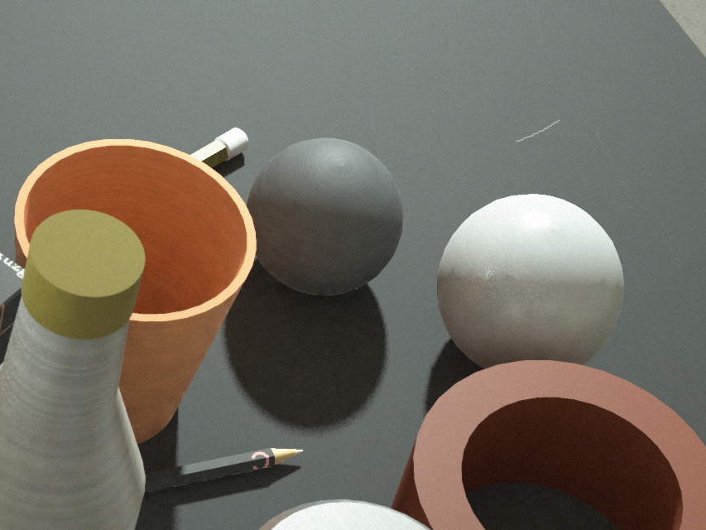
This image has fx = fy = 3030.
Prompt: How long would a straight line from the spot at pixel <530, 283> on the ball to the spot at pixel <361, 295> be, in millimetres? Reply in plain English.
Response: Around 83 millimeters.

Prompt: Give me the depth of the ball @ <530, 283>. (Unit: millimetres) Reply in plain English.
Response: About 1046 millimeters from the camera.

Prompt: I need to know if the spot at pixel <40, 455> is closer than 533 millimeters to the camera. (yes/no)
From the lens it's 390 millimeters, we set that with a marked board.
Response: yes

